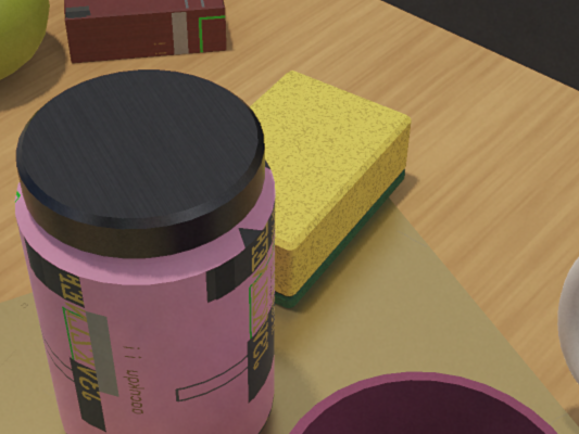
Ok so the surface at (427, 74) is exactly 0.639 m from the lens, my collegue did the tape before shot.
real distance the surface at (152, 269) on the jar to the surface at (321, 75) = 0.311 m
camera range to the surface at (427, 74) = 0.639 m
